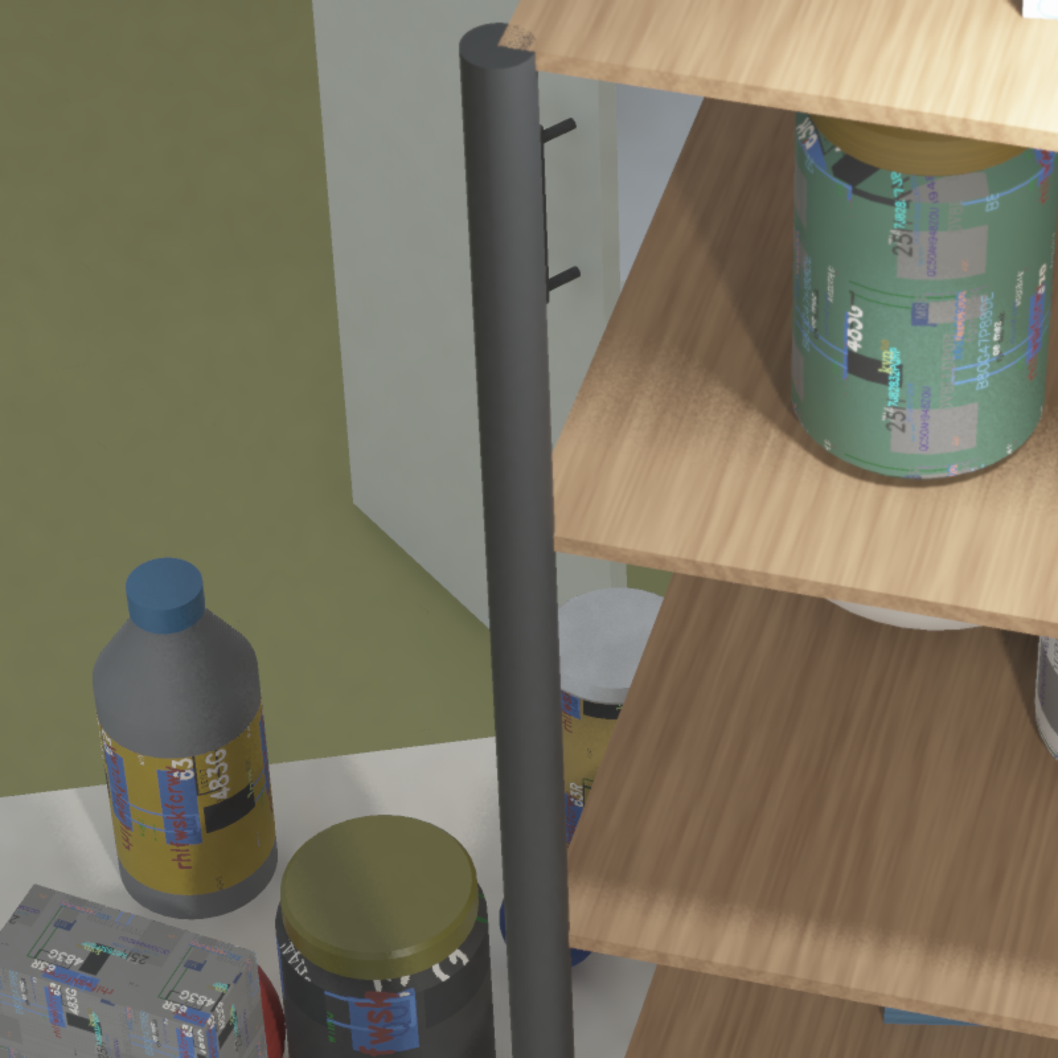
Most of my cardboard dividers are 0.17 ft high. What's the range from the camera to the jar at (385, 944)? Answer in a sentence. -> The z-distance from the camera to the jar at (385, 944) is 5.1 ft.
